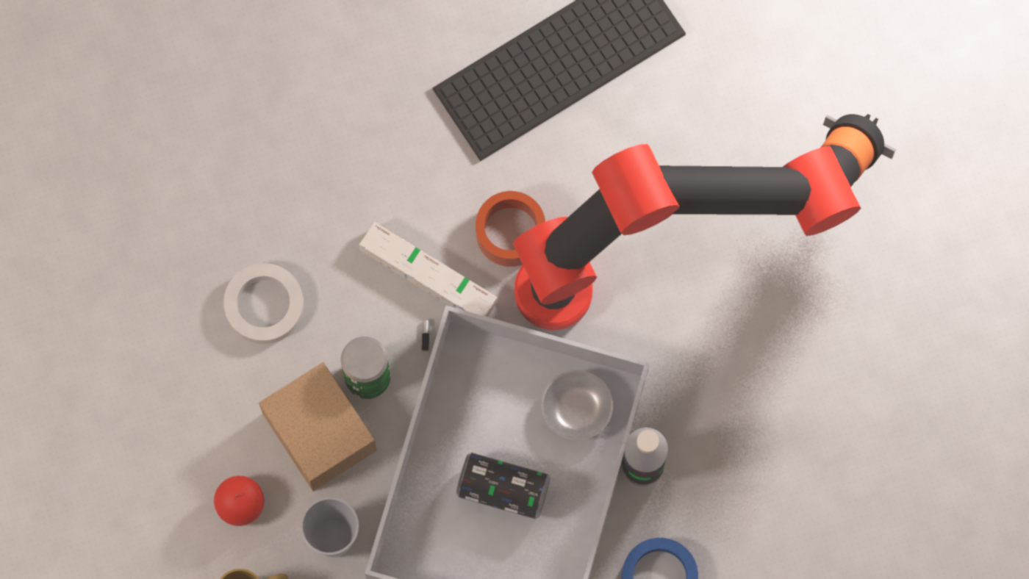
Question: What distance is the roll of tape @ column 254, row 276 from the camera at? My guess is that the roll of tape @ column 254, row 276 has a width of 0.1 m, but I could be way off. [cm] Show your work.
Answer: True size ≈ 11.1 cm
Endpoints: (226, 313), (301, 294)
Apparent size = √((301 − 226)² + (313 − 294)²) = 77 px
Focal length ≈ 3390 px
Depth = focal length × true size / apparent size = 3390 × 11.1 / 77 = 488.7 cm
